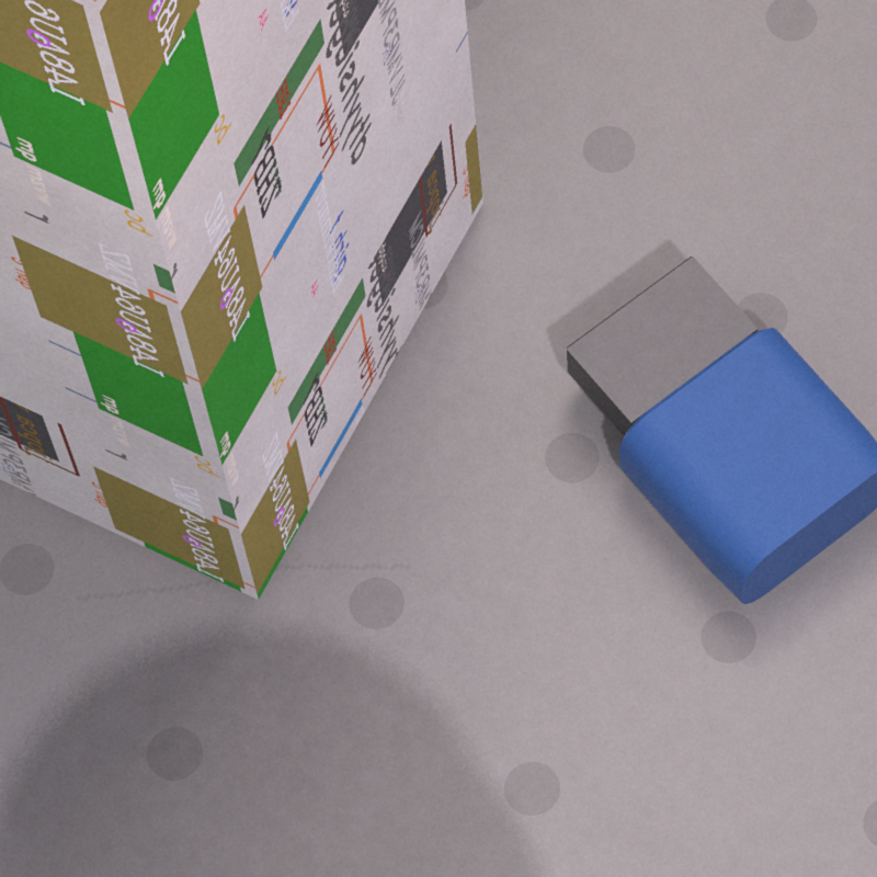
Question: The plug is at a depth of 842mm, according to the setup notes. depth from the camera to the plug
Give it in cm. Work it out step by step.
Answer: Depth ≈ 84.2 cm, as given
Answer: 84.2 cm
